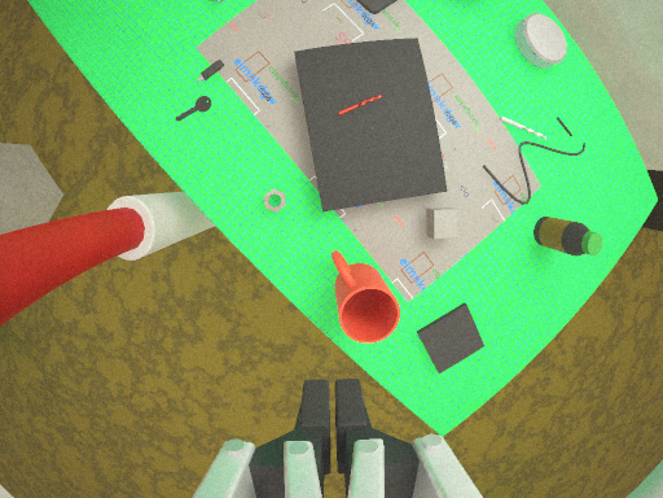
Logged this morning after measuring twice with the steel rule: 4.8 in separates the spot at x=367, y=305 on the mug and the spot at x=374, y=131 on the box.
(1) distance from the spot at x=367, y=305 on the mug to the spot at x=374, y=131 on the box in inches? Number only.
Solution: 4.8
